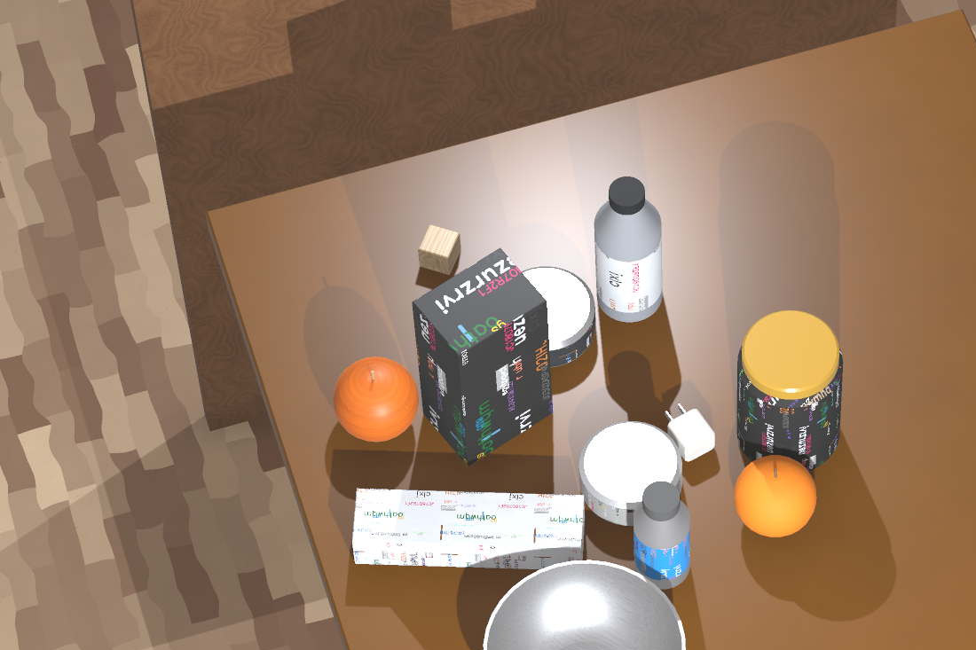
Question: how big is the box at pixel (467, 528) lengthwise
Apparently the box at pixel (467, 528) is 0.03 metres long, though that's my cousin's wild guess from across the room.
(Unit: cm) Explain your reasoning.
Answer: Distance from the camera ≈ 369.2 cm
Endpoints: (353, 525), (583, 532)
Span in pixels = √((583 − 353)² + (532 − 525)²) = 230 px
Focal length ≈ 4520 px
Actual span = distance from the camera × span in pixels / focal length = 369.2 × 230 / 4520 = 18.8 cm
